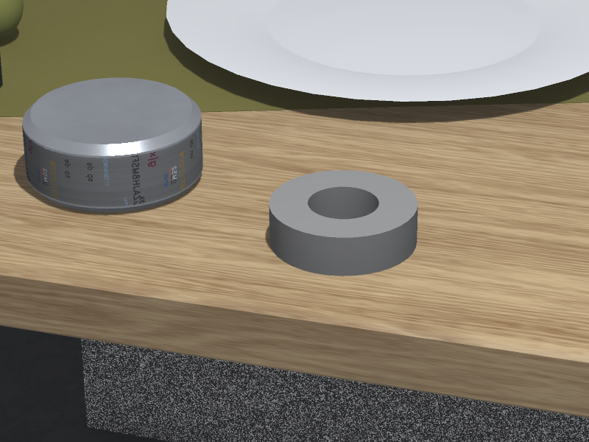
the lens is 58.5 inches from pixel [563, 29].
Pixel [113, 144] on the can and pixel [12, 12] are 11.4 inches apart.
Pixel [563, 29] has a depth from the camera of 58.5 inches.
